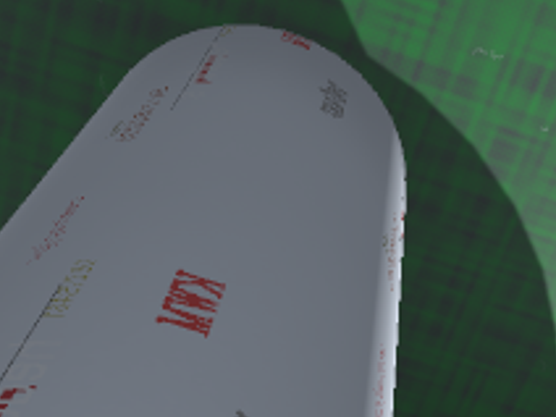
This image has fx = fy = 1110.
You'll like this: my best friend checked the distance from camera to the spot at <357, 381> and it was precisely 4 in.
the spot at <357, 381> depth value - 4 in
